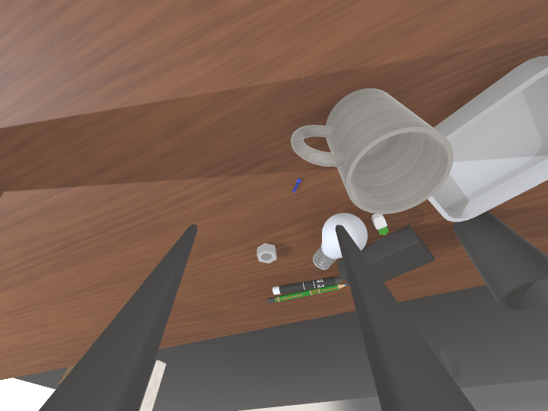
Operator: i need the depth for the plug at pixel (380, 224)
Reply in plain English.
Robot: It's about 29.8 centimeters away.
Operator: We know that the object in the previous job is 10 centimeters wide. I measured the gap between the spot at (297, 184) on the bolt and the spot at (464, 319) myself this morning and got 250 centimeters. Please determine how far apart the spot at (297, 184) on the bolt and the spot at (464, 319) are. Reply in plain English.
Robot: According to the information above, 250 centimeters.
